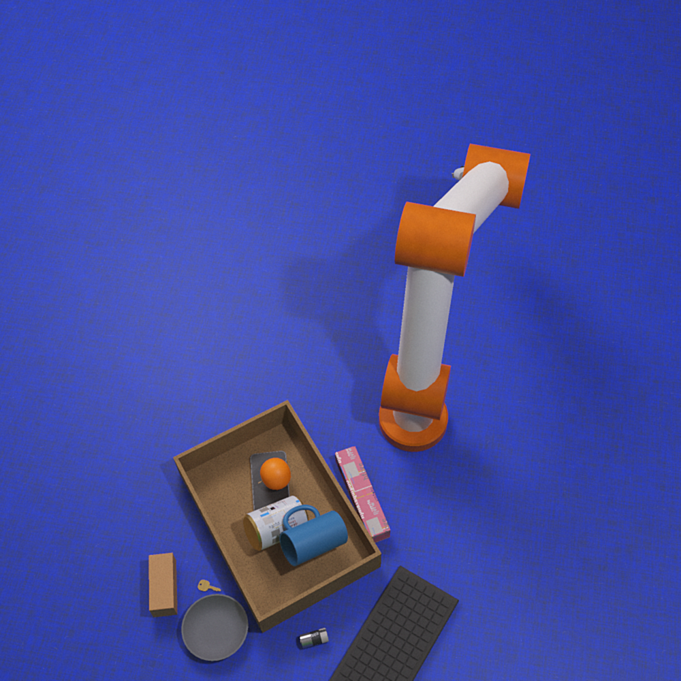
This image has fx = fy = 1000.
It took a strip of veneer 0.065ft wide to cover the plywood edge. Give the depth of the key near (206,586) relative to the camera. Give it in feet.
Roughly 6.4ft.
